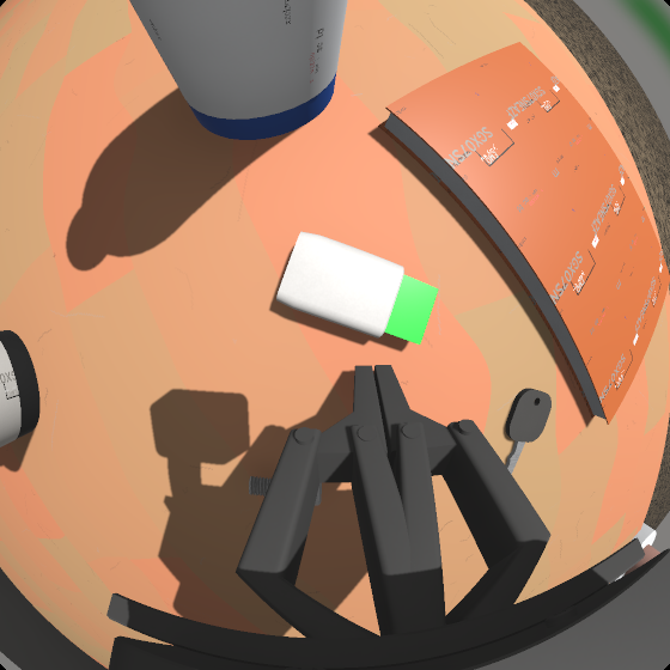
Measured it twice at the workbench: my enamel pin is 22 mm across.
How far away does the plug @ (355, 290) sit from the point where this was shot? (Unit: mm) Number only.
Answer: 91
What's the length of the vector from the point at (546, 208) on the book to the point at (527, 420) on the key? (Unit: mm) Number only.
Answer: 95
